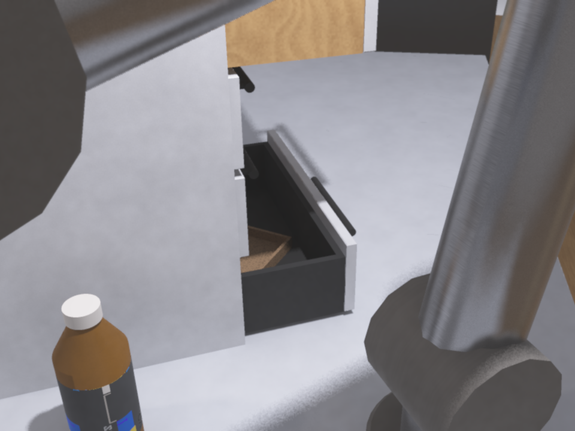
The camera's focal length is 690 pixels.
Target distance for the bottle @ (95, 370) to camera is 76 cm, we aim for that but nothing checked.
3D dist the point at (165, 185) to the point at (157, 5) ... 40 cm.
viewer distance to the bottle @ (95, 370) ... 56 cm.
